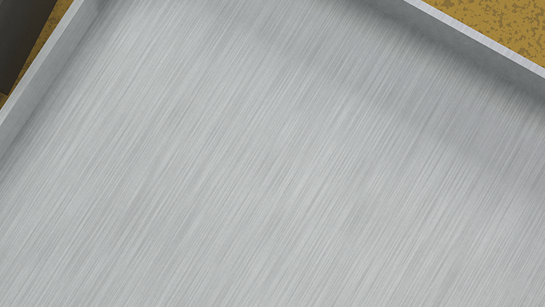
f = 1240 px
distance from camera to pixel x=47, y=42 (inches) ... 15.5
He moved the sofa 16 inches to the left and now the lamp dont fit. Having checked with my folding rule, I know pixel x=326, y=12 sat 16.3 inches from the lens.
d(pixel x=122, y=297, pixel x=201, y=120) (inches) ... 2.5
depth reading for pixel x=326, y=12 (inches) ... 16.3
